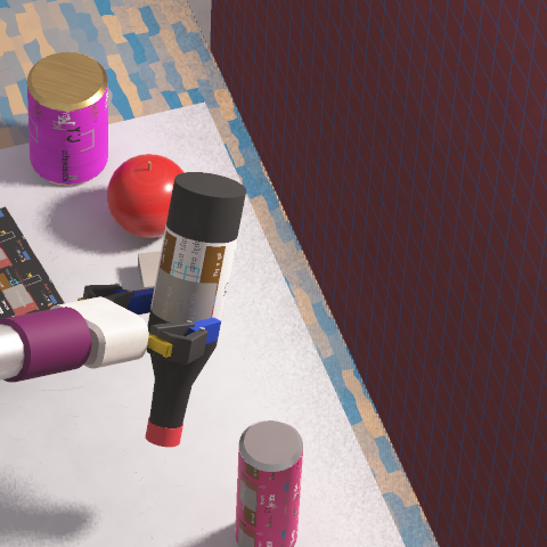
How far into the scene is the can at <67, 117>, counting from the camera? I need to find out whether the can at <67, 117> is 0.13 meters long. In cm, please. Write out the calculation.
True span ≈ 12.4 cm
Edges: (67, 52), (67, 184)
Span in the image = 184 - 52 = 132 px
Focal length ≈ 3220 px
Depth = focal length × true span / span in the image = 3220 × 12.4 / 132 = 302.5 cm
